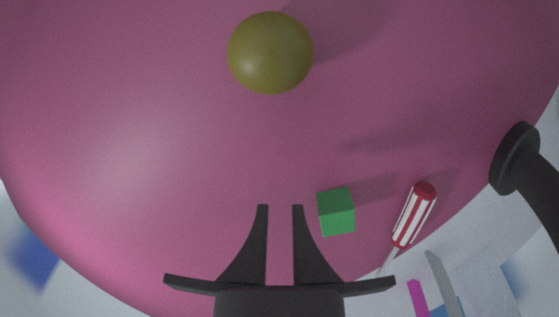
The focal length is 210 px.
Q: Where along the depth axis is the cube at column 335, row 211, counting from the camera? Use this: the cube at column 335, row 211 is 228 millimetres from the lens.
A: 228 millimetres
